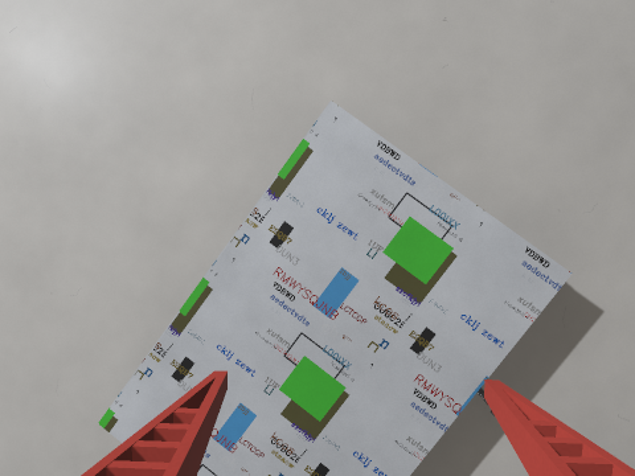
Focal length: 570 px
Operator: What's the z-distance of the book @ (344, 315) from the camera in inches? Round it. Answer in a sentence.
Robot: Seen from the camera, the book @ (344, 315) lies at a depth of 13 in.
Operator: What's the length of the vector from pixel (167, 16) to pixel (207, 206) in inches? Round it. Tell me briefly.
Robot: From pixel (167, 16) to pixel (207, 206) it is 5 in.
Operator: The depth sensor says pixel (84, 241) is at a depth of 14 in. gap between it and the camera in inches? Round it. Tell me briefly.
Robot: The depth of pixel (84, 241) is 14 in.
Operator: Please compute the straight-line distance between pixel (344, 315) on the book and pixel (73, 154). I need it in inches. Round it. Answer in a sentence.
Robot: From pixel (344, 315) on the book to pixel (73, 154) it is 8 in.
